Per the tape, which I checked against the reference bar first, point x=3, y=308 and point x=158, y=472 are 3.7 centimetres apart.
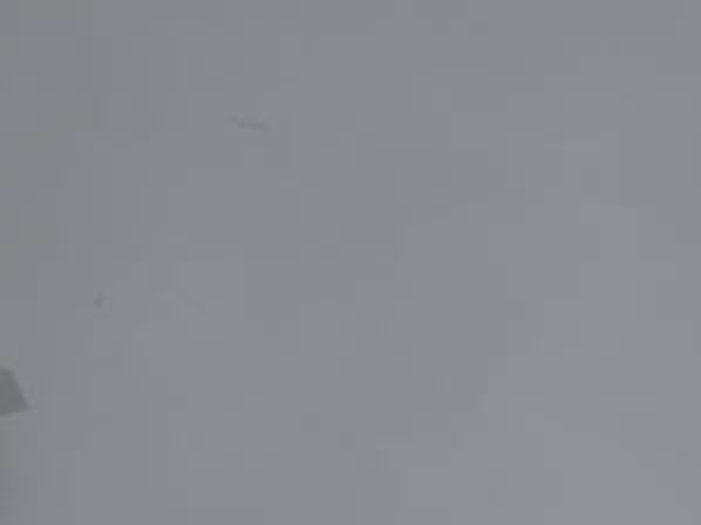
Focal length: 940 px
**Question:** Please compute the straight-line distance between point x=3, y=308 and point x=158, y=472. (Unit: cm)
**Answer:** According to the information above, 3.7 centimetres.

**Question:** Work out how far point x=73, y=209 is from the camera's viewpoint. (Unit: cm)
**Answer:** The camera is 15.3 centimetres from point x=73, y=209.

